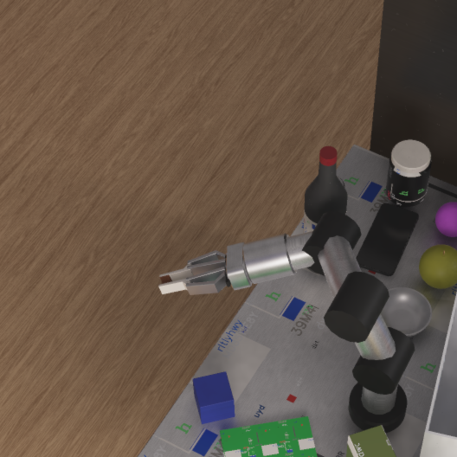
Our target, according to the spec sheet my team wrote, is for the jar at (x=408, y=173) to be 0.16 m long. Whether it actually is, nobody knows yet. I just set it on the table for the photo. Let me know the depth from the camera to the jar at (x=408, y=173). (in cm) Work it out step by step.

True size ≈ 13.0 cm
Opposite edges: (403, 206), (413, 140)
Size in the image = sqrt((413 - 403)^2 + (206 - 140)^2) = 67 px
Focal length ≈ 1270 px
Depth = focal length * true size / size in the image = 1270 * 13.0 / 67 = 246.4 cm
